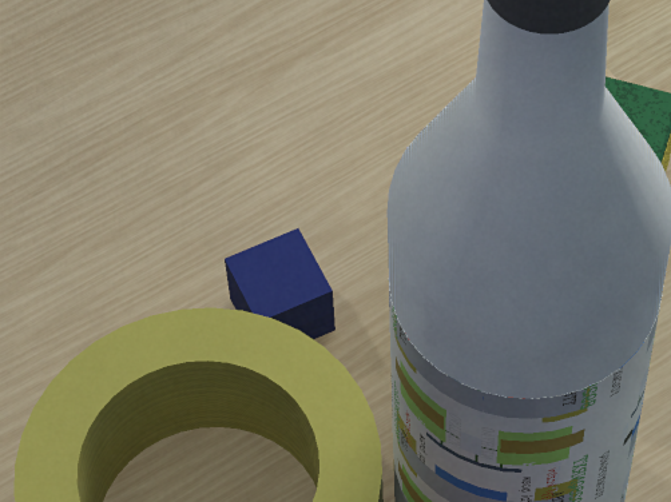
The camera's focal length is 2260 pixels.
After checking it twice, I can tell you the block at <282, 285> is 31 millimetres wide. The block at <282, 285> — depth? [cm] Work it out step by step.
Physical size ≈ 3.1 cm (as stated)
Endpoints: (241, 310), (324, 276)
Size in pixels = √((324 − 241)² + (310 − 276)²) = 90 px
Depth = focal length × physical size / size in pixels = 2260 × 3.1 / 90 = 77.8 cm
